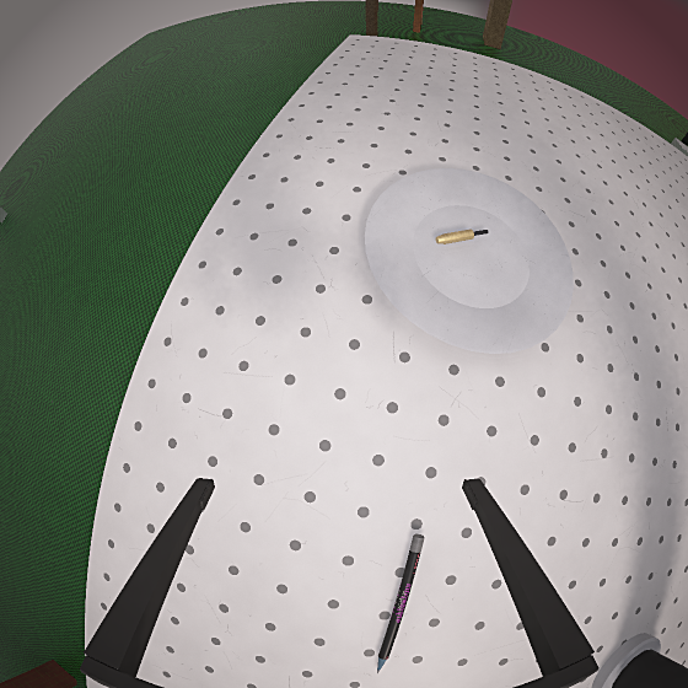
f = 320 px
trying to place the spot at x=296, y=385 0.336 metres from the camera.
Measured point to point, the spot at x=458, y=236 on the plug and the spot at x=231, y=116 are 1.721 metres apart.
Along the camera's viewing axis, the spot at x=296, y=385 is 0.239 metres out.
